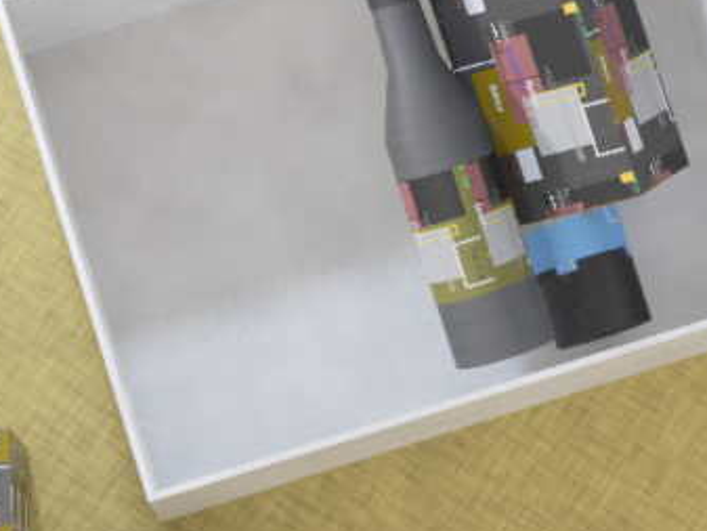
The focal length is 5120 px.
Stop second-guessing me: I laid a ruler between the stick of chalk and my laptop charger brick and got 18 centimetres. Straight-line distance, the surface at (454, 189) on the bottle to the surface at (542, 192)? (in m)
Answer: 0.06 meters
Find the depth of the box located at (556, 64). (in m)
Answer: 2.94 meters
